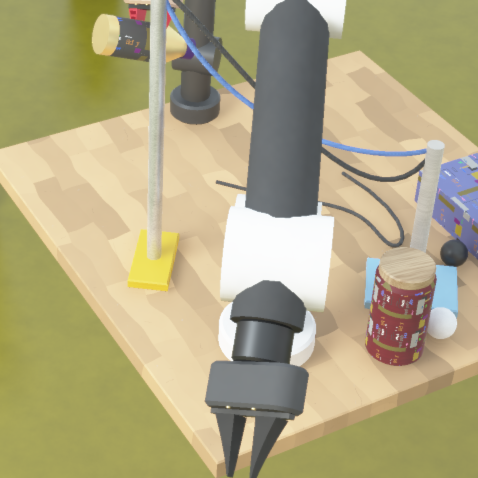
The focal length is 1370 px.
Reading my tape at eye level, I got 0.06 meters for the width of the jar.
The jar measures 0.06 meters across.
